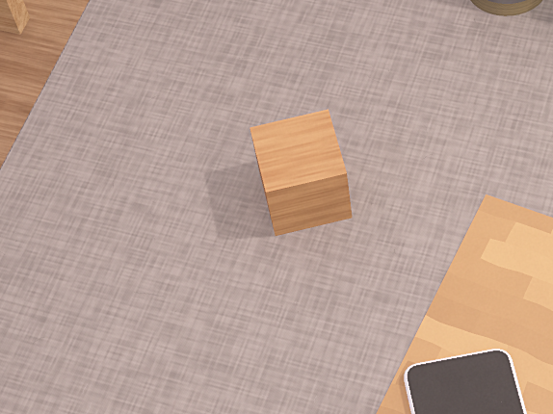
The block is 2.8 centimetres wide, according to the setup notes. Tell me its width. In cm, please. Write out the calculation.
Actual size ≈ 2.8 cm (your figure)
So the width is 2.8 cm.
